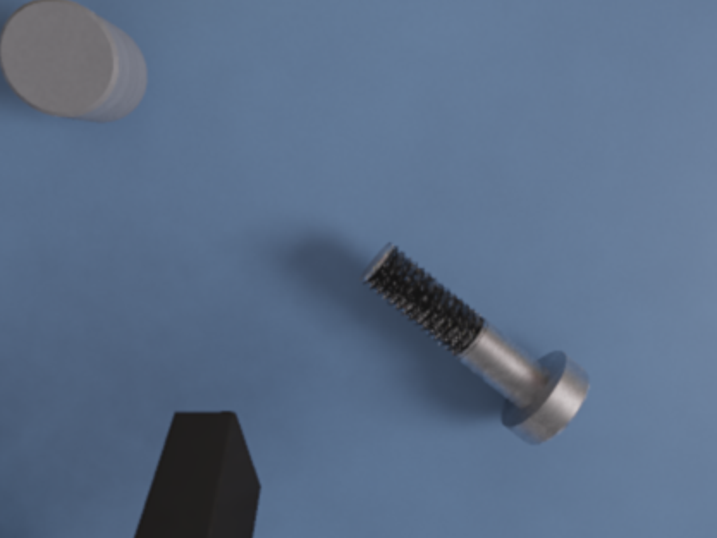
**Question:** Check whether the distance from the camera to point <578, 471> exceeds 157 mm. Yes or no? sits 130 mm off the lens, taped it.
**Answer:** no

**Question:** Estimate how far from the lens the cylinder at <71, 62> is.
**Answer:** The camera is 103 mm from the cylinder at <71, 62>.

